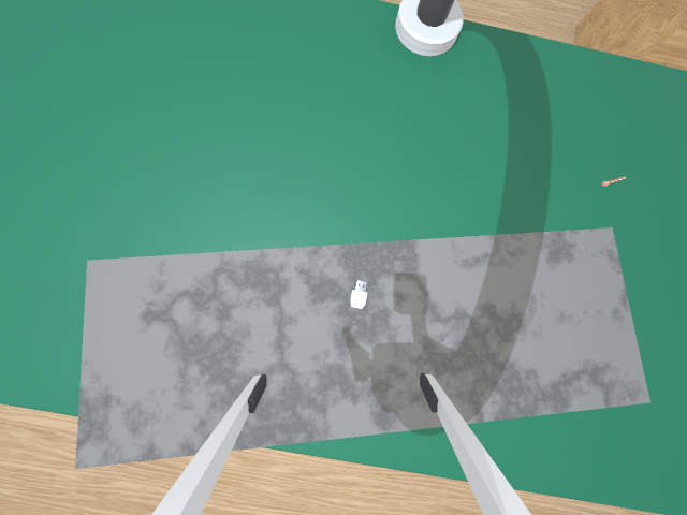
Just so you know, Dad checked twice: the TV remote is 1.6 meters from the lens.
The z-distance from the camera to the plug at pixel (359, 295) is 0.303 meters.
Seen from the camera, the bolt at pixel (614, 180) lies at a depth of 0.351 meters.
